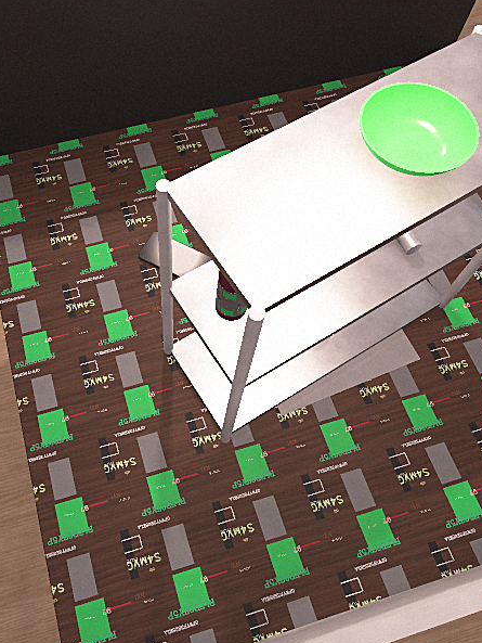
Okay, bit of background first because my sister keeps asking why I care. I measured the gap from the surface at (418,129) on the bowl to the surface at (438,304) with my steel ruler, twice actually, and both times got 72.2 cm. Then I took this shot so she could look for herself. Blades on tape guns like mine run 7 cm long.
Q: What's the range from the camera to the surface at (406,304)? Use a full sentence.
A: Along the camera's viewing axis, the surface at (406,304) is 169.9 cm out.
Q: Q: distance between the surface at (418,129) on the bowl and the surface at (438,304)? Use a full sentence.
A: Taking depth into account, the surface at (418,129) on the bowl and the surface at (438,304) are 72.2 cm apart.
